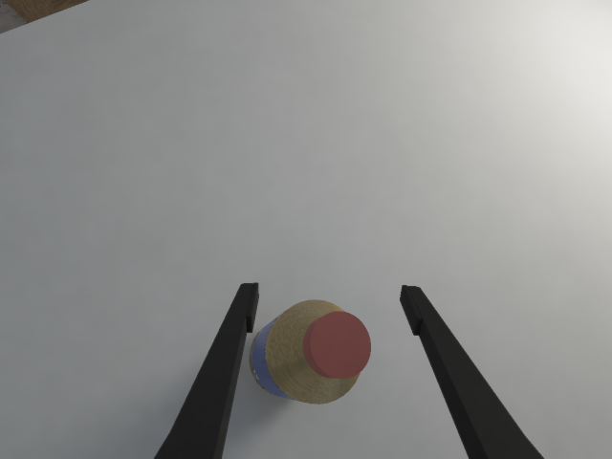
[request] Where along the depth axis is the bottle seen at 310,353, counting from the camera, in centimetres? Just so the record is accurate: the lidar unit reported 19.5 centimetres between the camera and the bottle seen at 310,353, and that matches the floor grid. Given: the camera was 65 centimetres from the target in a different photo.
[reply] Based on your figure, 19.5 centimetres.
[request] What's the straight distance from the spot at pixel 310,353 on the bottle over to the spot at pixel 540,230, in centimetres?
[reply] Straight line: 42.4 centimetres.
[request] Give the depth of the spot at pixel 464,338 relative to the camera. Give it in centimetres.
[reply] It's 38.3 centimetres away.
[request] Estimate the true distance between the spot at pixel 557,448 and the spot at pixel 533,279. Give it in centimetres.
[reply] It comes to 18 centimetres.
